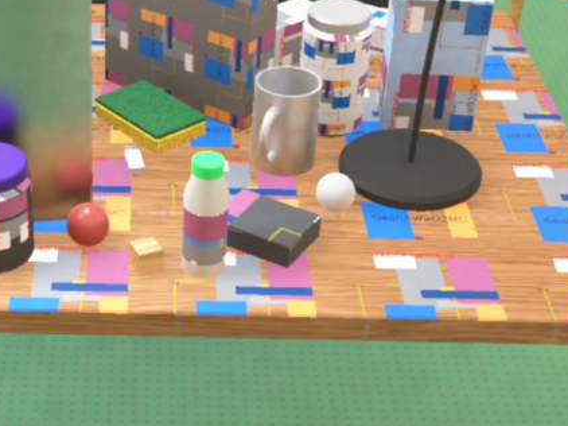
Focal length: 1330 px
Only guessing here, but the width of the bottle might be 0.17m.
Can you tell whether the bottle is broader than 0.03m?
yes
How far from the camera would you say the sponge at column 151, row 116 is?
1.49m
